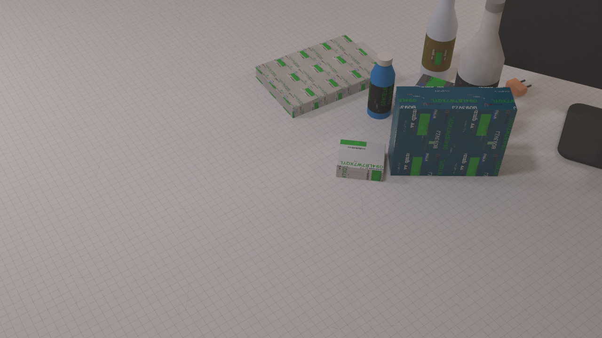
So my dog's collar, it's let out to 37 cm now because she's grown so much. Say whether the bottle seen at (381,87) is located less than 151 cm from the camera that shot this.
Yes.
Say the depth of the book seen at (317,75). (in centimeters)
Roughly 143 cm.
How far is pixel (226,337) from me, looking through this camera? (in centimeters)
Roughly 103 cm.
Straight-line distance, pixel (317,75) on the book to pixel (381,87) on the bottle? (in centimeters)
Roughly 17 cm.
